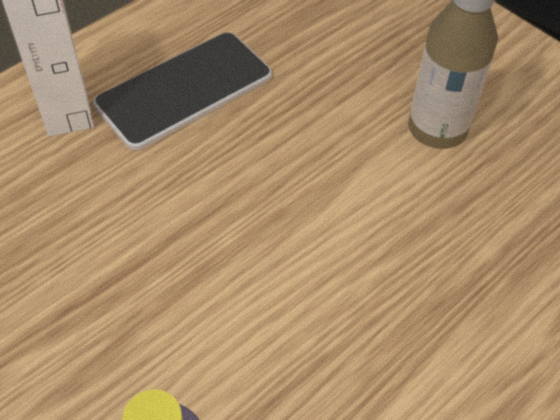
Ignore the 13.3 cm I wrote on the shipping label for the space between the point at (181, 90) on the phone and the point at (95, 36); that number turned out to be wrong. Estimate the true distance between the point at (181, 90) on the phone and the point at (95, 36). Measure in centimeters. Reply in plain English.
roughly 12 cm
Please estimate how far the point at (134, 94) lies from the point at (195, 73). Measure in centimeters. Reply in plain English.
6 cm
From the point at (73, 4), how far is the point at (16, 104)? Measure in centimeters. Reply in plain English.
Straight line: 138.5 cm.
